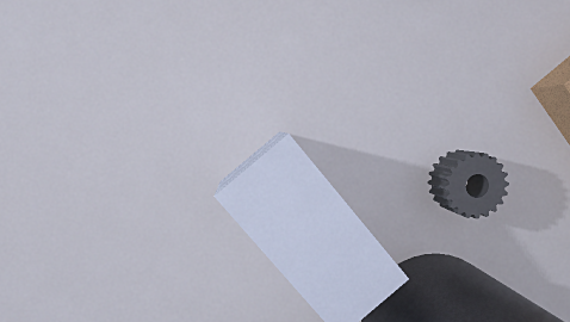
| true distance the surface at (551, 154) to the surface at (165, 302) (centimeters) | 21.2 |
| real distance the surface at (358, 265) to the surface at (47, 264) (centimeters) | 14.8 |
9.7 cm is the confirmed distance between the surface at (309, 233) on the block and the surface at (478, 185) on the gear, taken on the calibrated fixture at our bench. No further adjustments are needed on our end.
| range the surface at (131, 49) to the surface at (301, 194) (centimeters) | 10.8 |
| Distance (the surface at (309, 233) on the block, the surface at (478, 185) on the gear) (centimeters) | 9.7 |
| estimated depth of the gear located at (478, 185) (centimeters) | 23.9 |
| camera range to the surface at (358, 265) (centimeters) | 19.8 |
